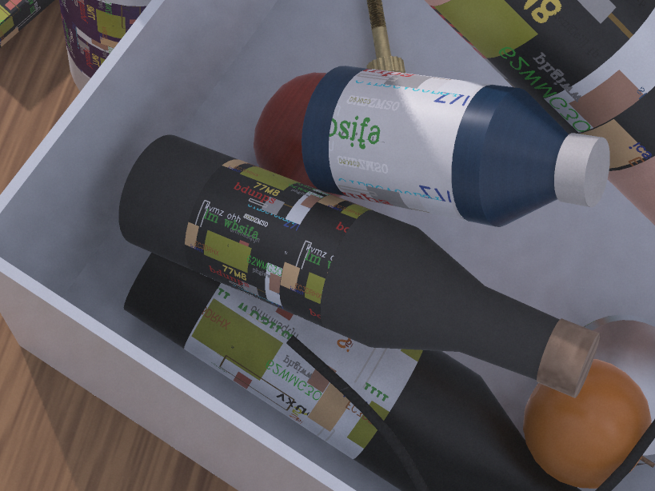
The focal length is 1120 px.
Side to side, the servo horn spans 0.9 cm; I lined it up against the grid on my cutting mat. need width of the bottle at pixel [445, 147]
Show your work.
Depth ~ 49.6 cm
Opposite edges: (444, 216), (467, 80)
Span in pixels = sqrt((467 - 444)**2 + (216 - 80)**2) = 138 px
Actual span = depth * span in pixels / focal length = 49.6 * 138 / 1120 = 6.1 cm
